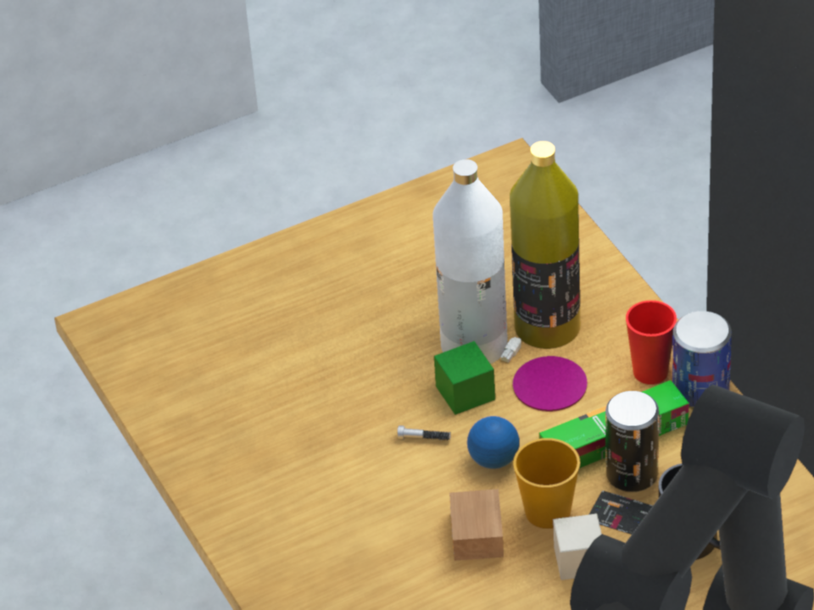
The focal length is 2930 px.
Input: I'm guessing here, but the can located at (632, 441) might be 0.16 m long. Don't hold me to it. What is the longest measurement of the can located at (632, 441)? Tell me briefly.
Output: 0.13 m, roughly.
